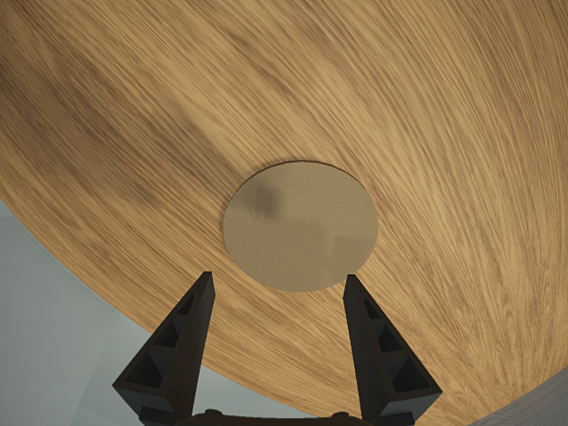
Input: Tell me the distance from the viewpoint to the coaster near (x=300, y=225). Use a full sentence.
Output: The z-distance from the camera to the coaster near (x=300, y=225) is 17.9 centimetres.
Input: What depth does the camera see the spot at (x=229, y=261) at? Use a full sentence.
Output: Relative to the camera, the spot at (x=229, y=261) sits at a depth of 20.1 centimetres.
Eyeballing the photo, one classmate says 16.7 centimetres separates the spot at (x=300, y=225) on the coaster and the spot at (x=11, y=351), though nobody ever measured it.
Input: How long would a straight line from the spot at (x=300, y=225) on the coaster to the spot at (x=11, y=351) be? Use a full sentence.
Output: A straight line from the spot at (x=300, y=225) on the coaster to the spot at (x=11, y=351) would be 142.4 centimetres long.
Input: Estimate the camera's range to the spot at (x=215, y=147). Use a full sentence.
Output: The spot at (x=215, y=147) has a depth from the camera of 15.8 centimetres.
